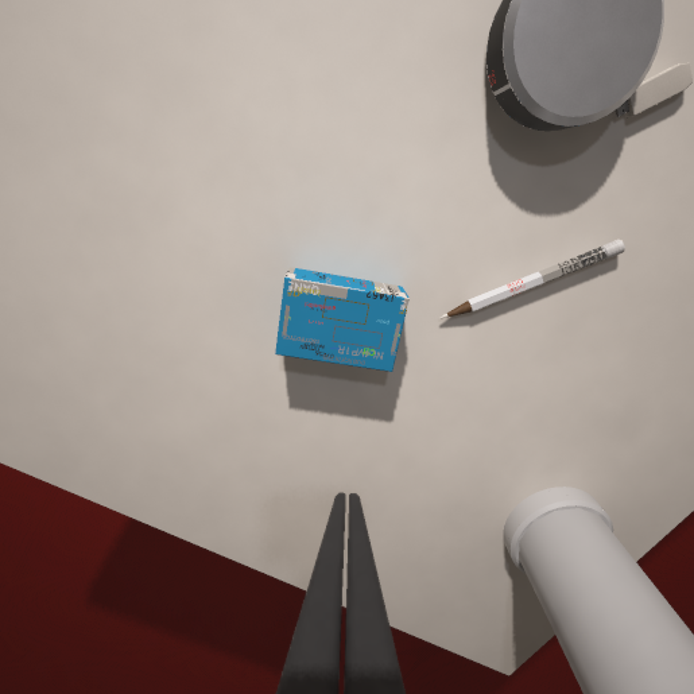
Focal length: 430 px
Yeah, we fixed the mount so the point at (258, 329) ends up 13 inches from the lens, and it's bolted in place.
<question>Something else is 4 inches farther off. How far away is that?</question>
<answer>17 inches</answer>
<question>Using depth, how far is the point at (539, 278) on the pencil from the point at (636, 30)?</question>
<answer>6 inches</answer>
